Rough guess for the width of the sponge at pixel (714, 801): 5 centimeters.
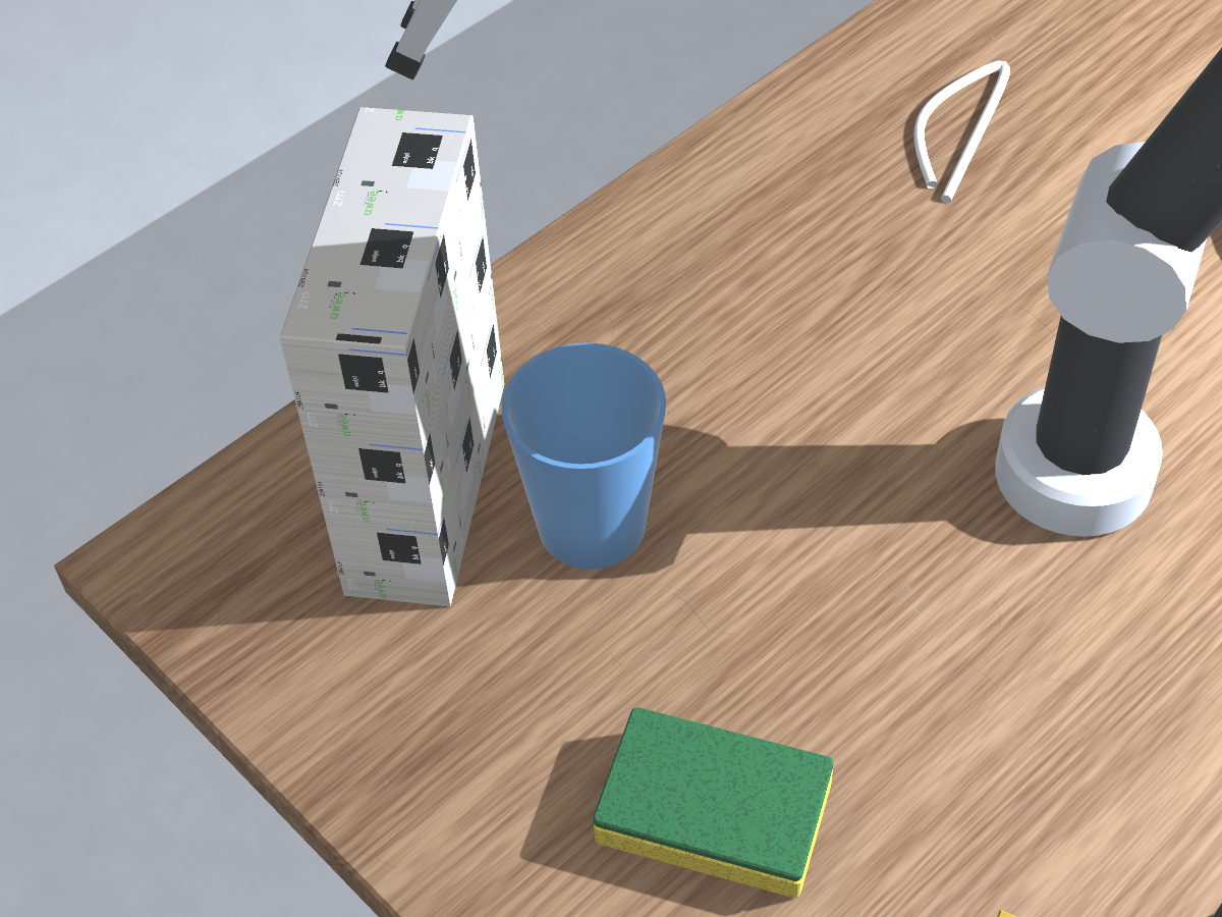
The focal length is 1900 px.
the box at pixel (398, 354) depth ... 87 centimeters
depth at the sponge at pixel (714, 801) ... 92 centimeters
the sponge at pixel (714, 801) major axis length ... 10 centimeters
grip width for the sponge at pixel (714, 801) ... 7 centimeters
